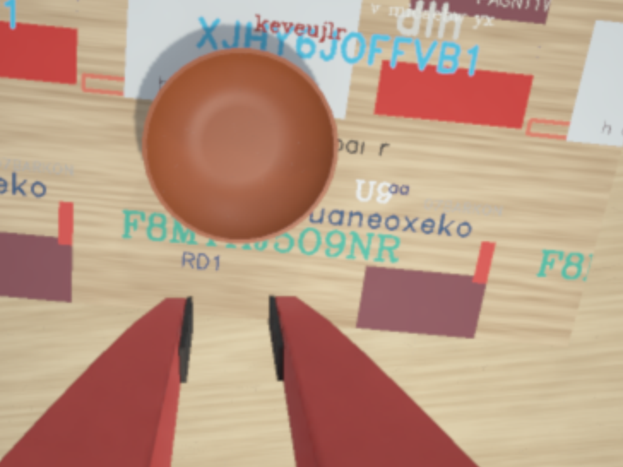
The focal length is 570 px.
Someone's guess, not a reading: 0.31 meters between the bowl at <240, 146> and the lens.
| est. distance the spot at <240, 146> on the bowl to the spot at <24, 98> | 0.16 meters. |
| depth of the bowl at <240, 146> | 0.41 meters. |
